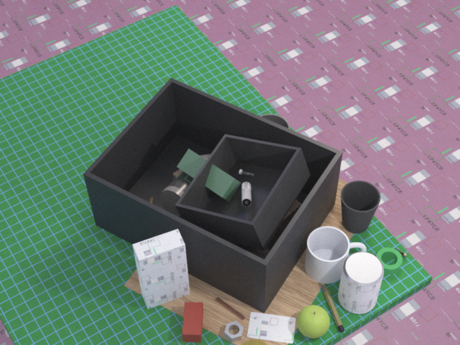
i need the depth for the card 1.51 meters.
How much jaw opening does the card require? 0.05 meters.
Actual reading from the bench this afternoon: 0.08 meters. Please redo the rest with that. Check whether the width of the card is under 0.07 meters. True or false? False.
